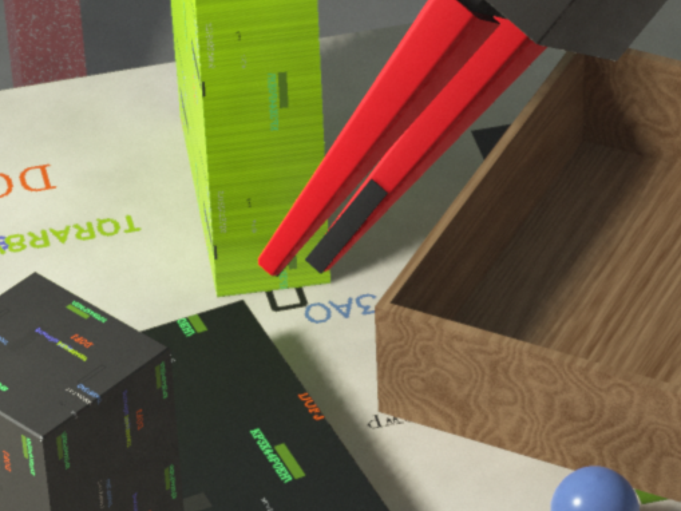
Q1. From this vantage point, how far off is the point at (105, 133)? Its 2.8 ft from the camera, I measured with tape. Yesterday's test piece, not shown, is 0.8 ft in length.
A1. 2.8 ft

